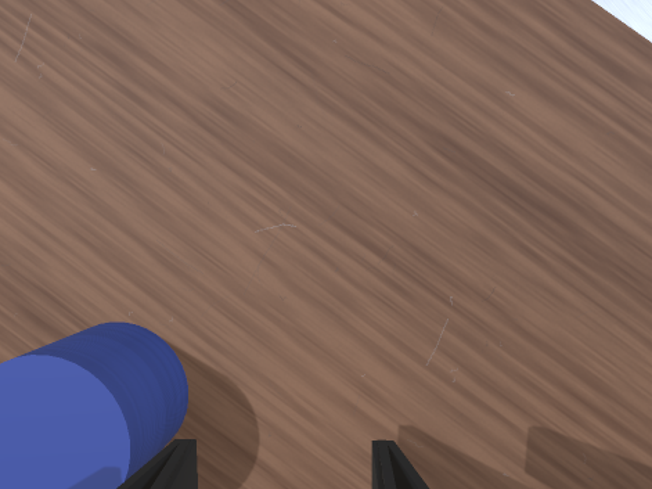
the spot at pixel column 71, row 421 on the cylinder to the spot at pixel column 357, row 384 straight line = 82 millimetres
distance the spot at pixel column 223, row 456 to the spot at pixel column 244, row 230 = 73 millimetres
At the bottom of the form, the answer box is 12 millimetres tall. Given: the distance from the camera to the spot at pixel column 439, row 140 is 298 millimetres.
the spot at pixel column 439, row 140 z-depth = 298 millimetres
